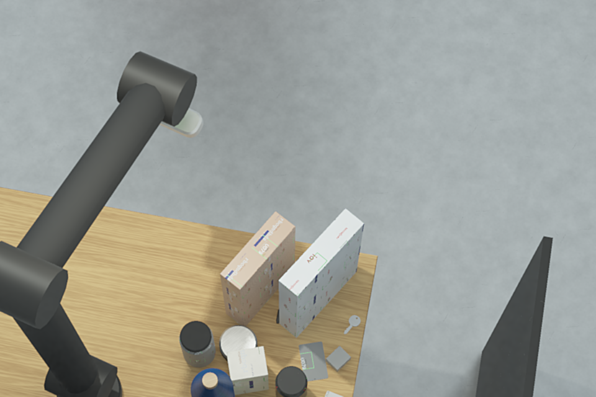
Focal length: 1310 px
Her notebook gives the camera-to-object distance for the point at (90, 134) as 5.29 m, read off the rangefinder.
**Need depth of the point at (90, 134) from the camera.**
5.29 m.

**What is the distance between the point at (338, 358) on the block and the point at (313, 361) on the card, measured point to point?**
0.08 m.

